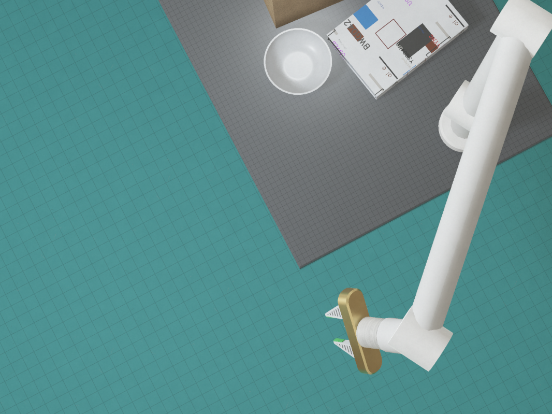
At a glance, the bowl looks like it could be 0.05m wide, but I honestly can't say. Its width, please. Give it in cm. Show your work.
Depth: about 260.0 cm
Endpoints: (264, 61), (331, 61)
Size in pixels = 331 - 264 = 67 px
Focal length: about 1380 px
Physical size = depth * size in pixels / focal length = 260.0 * 67 / 1380 = 12.6 cm
